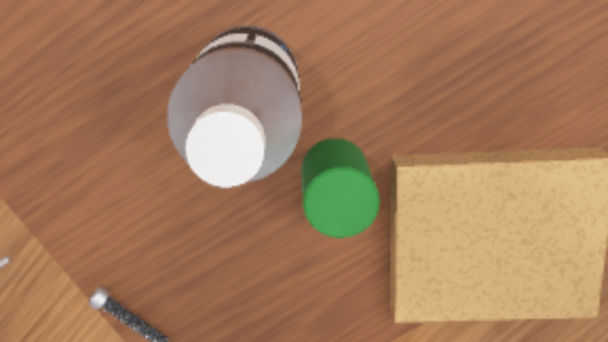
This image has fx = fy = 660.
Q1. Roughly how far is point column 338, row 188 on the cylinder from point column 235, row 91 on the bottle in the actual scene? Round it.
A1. about 4in

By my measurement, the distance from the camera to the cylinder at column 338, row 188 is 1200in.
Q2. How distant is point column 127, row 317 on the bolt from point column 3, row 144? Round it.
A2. about 5in

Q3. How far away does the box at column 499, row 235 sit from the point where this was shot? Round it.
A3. about 16in

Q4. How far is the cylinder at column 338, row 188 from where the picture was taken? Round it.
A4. Roughly 14in. The 1200in figure must have the wrong number or unit.

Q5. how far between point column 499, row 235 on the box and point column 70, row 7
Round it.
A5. about 11in

